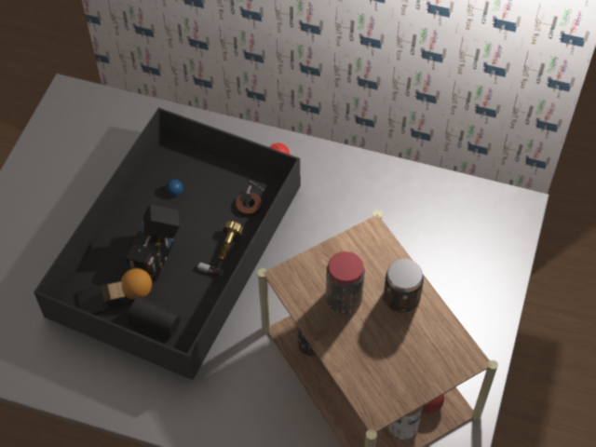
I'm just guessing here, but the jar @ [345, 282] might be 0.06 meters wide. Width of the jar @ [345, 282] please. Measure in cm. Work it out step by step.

Distance from the camera ≈ 219.7 cm
Endpoints: (325, 281), (363, 283)
Apparent span = √((363 - 325)² + (283 - 281)²) = 38 px
Focal length ≈ 1080 px
Real span = distance from the camera · apparent span / focal length = 219.7 · 38 / 1080 = 7.7 cm
